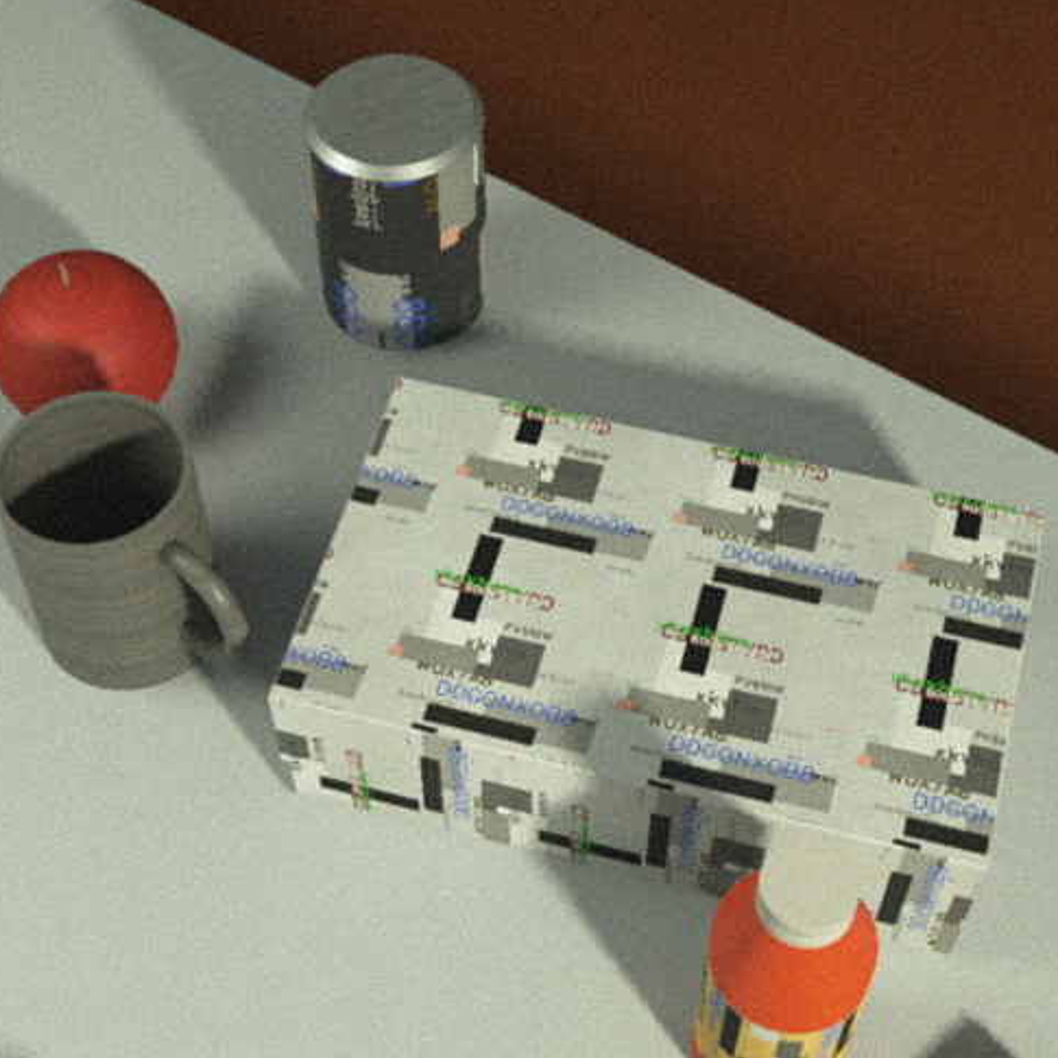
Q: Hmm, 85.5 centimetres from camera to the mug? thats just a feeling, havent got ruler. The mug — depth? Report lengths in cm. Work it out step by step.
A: Real size ~ 7.1 cm
Opposite edges: (19, 574), (204, 515)
Size in pixels = sqrt((204 - 19)**2 + (574 - 515)**2) = 194 px
Focal length ~ 1980 px
Distance from the camera = focal length * real size / size in pixels = 1980 * 7.1 / 194 = 72.5 cm
